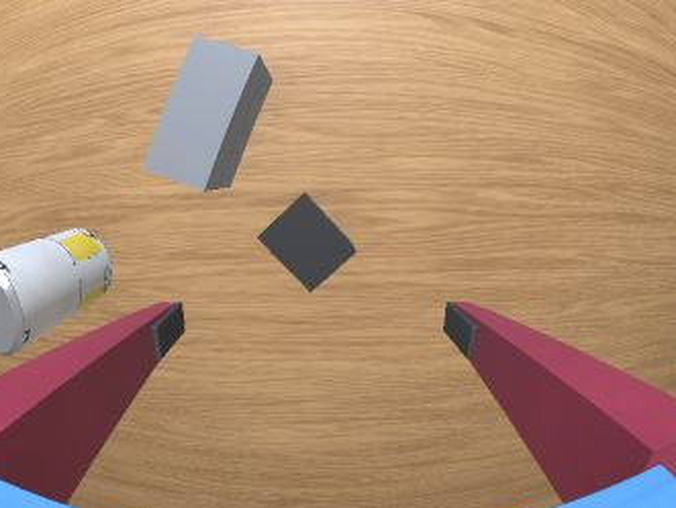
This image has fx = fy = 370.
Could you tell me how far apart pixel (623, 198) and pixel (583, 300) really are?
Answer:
10.8 cm
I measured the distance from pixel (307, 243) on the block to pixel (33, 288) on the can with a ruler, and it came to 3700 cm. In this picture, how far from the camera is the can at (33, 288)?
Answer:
17.1 cm
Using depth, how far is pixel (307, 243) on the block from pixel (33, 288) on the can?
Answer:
Roughly 18.3 cm. The 3700 cm figure must have the wrong number or unit.
